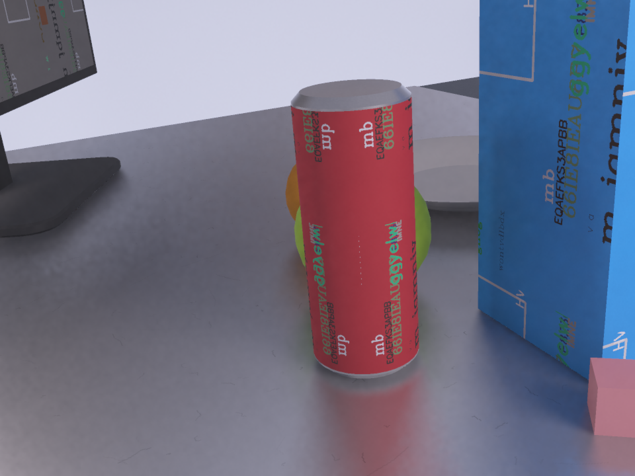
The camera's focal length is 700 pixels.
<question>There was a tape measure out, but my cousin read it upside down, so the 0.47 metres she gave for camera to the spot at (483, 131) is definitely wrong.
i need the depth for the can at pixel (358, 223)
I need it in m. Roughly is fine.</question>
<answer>0.3</answer>
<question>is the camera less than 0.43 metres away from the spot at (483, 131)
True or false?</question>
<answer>True</answer>
